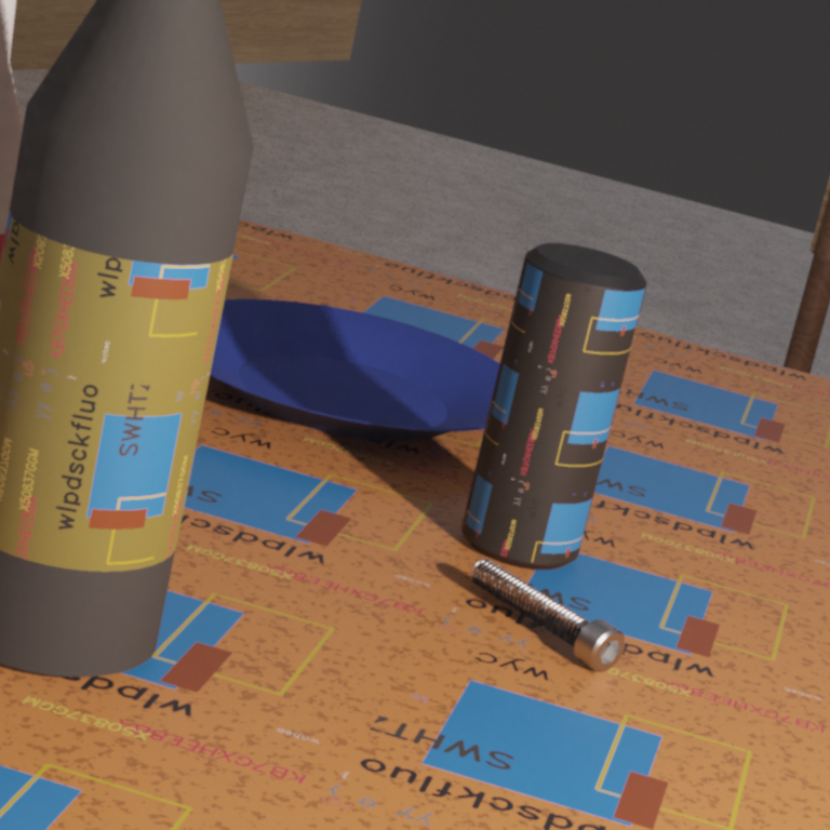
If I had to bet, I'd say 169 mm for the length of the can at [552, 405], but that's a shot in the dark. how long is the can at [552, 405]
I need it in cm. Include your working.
Depth ~ 98.0 cm
Endpoints: (512, 564), (591, 248)
Span in the image = sqrt((591 - 512)**2 + (564 - 248)**2) = 326 px
Focal length ~ 2290 px
True span = depth * span in the image / focal length = 98.0 * 326 / 2290 = 14.0 cm
